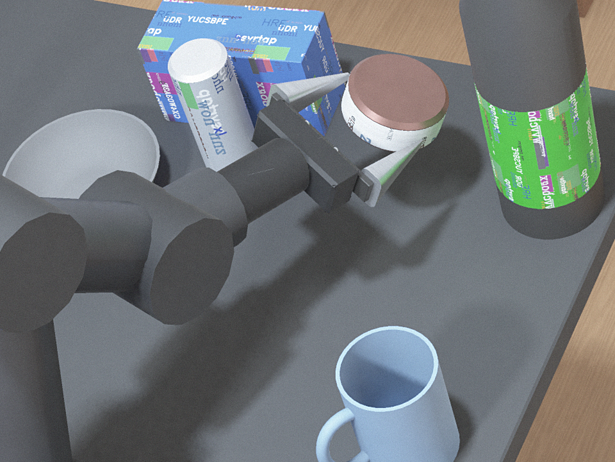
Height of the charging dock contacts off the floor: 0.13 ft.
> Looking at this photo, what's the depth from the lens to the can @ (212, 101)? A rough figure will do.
approx. 5 ft
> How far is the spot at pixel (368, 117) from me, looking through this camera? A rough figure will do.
approx. 5 ft
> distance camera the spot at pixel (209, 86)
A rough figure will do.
approx. 5 ft
